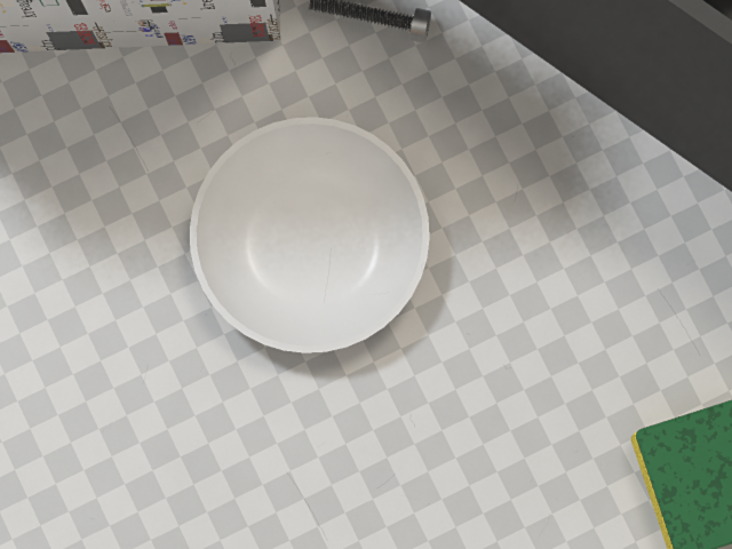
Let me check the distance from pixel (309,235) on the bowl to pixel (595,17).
The vector from pixel (309,235) on the bowl to pixel (595,17) has a length of 17 cm.
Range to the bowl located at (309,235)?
The bowl located at (309,235) has a depth from the camera of 90 cm.
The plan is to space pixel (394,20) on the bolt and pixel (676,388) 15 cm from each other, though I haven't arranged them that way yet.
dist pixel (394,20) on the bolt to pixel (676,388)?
The vector from pixel (394,20) on the bolt to pixel (676,388) has a length of 21 cm.
